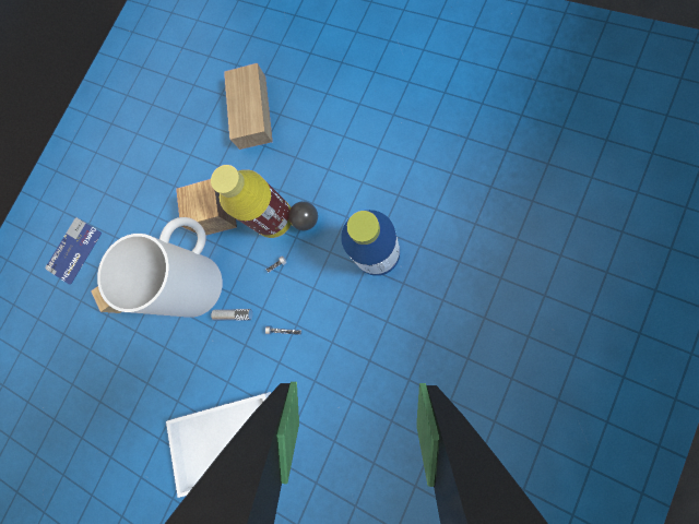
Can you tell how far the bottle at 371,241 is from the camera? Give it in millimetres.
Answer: 372
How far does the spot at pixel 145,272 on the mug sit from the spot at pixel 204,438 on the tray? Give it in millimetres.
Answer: 217
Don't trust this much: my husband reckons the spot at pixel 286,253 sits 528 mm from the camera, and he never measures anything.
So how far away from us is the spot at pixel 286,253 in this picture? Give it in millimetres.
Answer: 507
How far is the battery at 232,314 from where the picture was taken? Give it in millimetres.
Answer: 490
